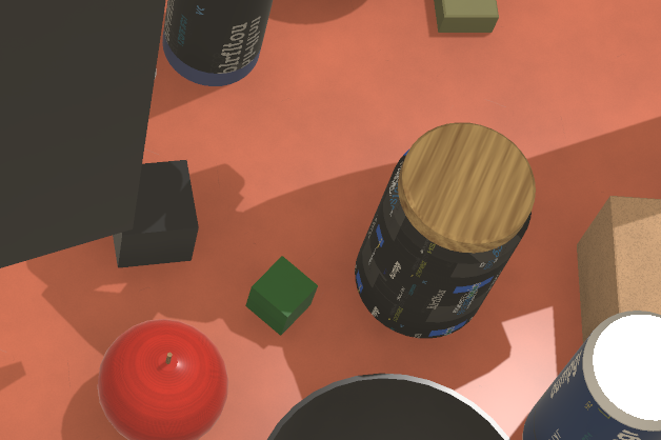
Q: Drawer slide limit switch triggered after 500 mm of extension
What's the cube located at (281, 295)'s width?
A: 31 mm
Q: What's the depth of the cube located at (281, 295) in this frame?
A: 984 mm
